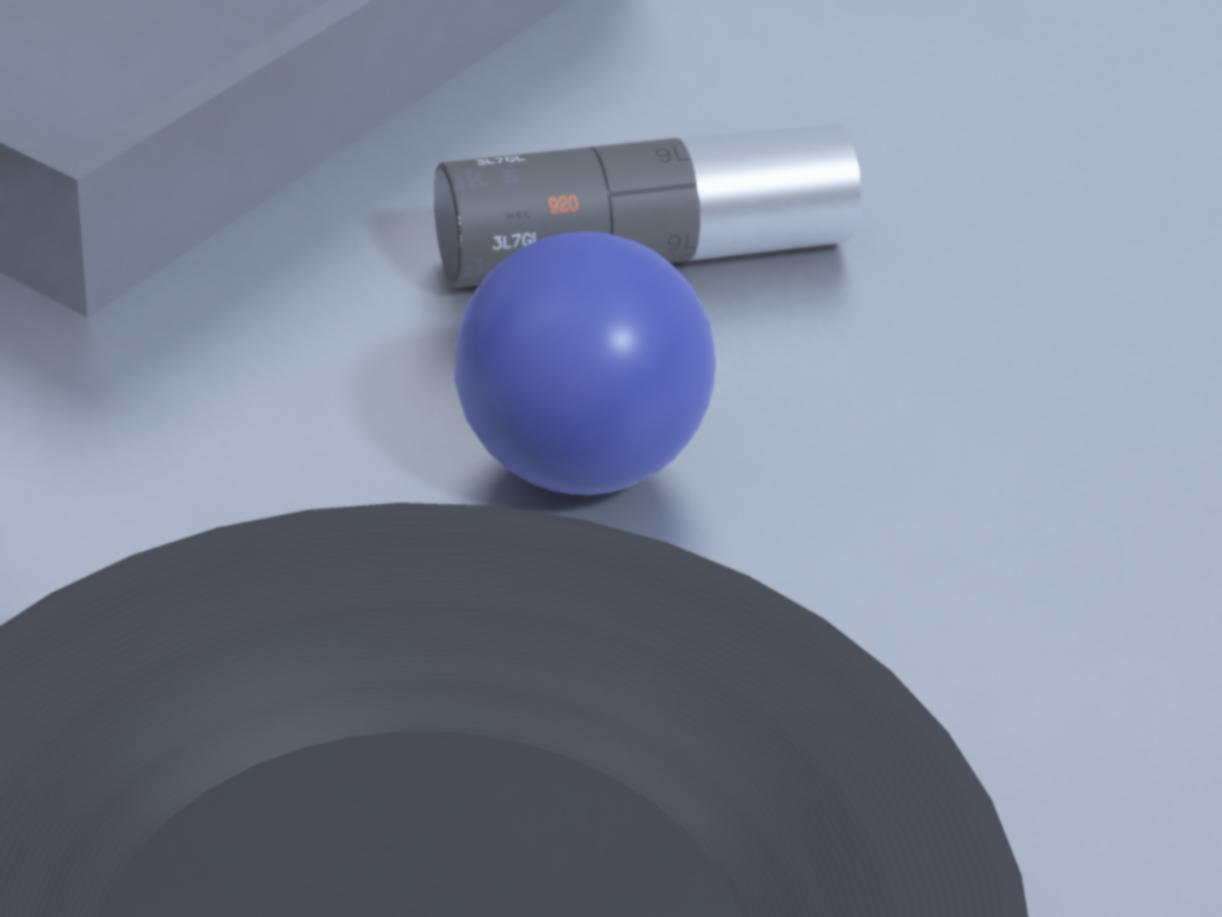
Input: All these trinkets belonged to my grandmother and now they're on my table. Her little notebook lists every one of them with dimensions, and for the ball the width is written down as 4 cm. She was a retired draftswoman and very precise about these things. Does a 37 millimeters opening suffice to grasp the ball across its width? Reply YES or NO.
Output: NO
